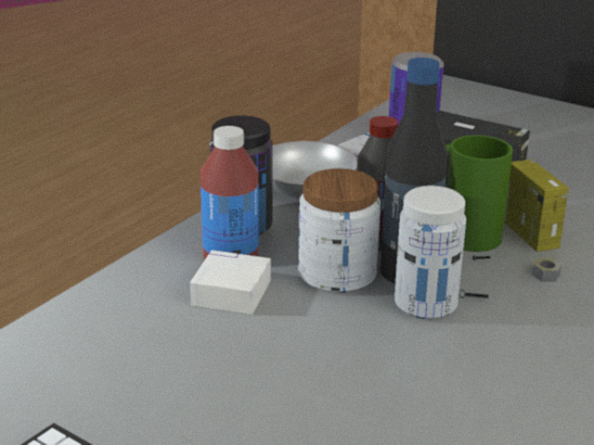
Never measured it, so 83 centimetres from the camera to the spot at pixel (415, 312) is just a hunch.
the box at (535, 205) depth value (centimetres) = 113.6
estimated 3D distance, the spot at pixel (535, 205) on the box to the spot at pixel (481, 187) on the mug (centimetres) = 7
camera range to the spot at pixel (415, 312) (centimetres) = 102.1
